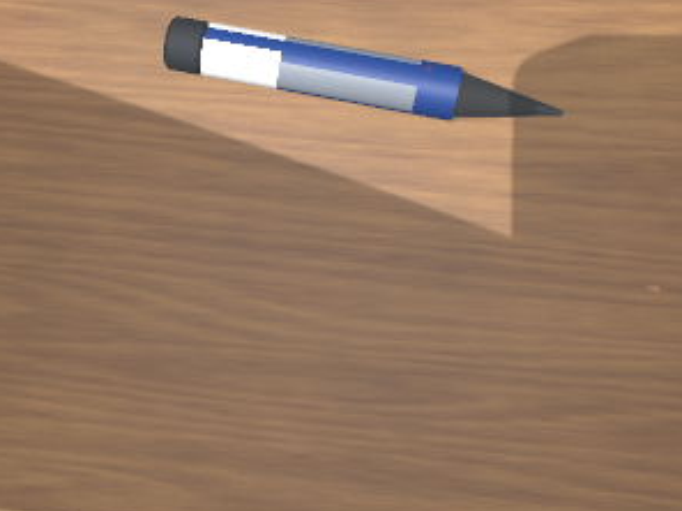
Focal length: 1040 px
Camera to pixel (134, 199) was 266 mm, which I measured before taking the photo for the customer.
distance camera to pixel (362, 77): 254 mm
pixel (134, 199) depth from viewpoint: 266 mm
